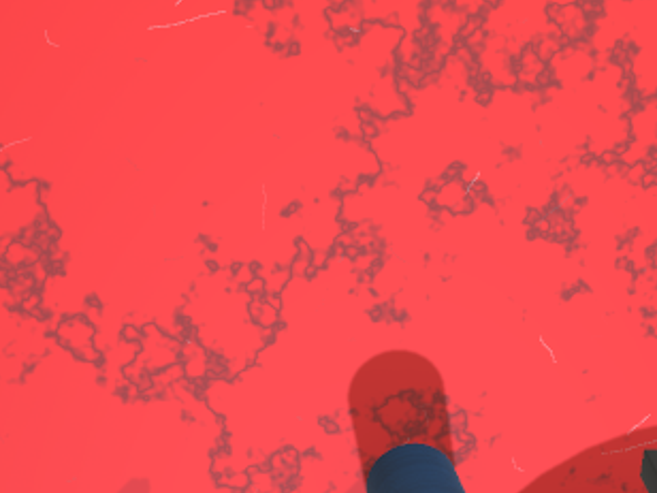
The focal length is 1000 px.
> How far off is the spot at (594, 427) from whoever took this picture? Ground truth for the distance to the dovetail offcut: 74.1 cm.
28.7 cm
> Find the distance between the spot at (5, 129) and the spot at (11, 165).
0.9 cm
